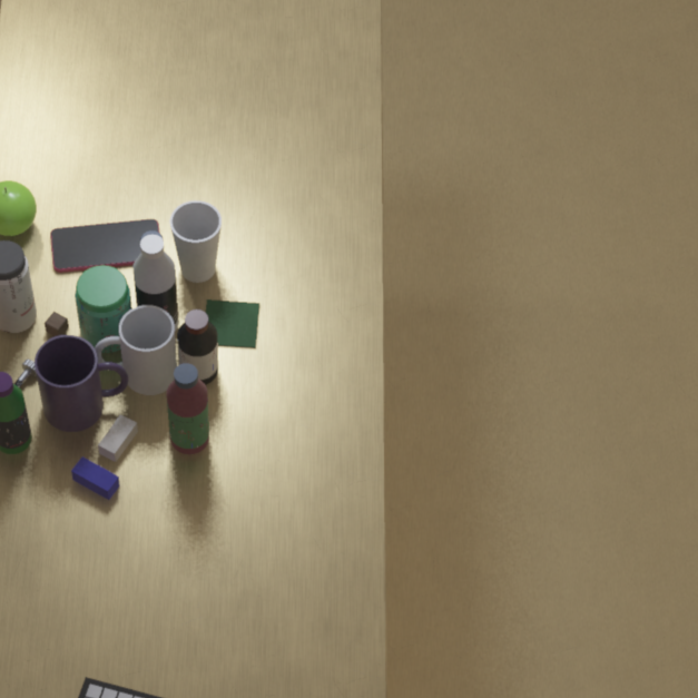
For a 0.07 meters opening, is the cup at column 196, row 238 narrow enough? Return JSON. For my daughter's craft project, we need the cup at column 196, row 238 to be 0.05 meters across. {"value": true}
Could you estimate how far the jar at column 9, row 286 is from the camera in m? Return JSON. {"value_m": 2.41}
